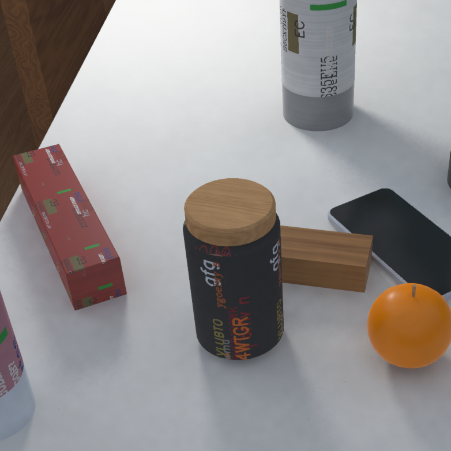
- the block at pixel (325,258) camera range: 710 millimeters
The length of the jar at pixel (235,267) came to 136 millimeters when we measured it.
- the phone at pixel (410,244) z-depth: 753 millimeters
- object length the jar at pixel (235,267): 136 millimeters
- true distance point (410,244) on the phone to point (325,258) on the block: 88 millimeters
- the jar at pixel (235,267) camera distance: 598 millimeters
